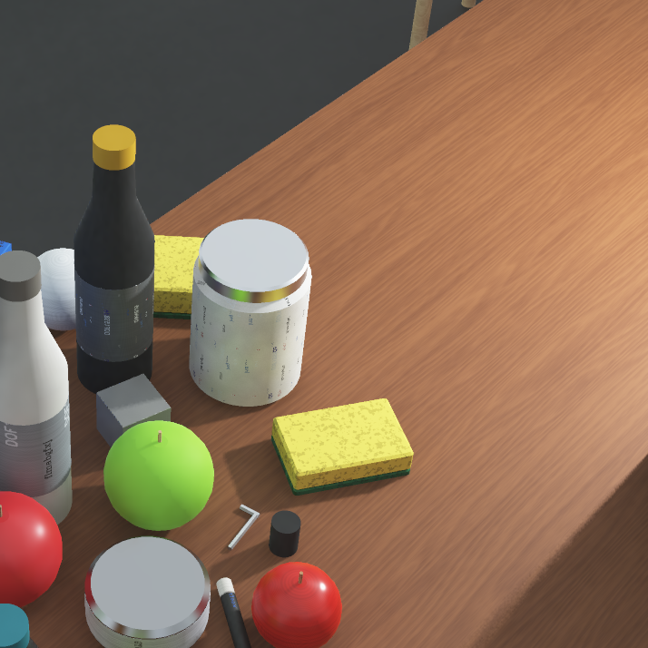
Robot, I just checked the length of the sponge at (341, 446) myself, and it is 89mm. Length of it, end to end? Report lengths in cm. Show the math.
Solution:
Physical size ≈ 8.9 cm (your figure)
No estimate is needed, so the answer is 8.9 cm.
